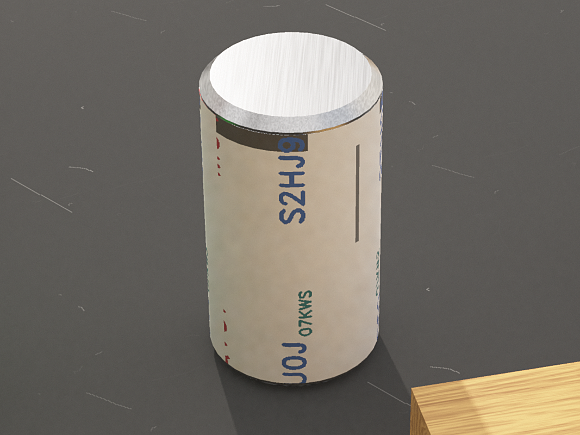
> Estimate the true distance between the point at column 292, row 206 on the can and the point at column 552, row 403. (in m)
Close to 0.115 metres.
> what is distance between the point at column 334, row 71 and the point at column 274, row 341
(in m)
Roughly 0.105 metres.
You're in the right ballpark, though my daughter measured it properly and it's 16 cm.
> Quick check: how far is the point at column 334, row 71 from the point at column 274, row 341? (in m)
Straight line: 0.16 metres.
